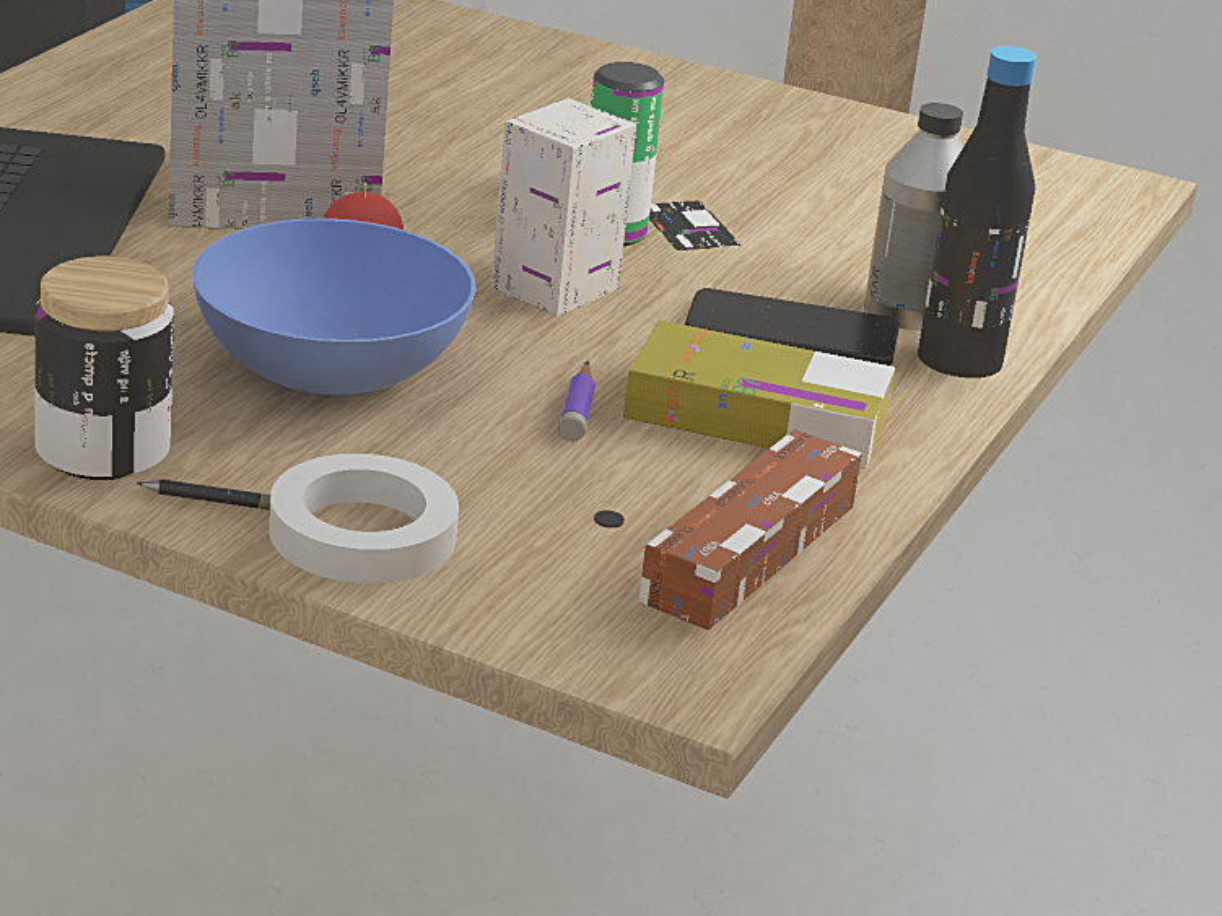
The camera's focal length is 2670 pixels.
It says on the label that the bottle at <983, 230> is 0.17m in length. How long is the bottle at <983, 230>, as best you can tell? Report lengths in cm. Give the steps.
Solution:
Physical size = 17.0 cm (from the question)
So the length is 17.0 cm.
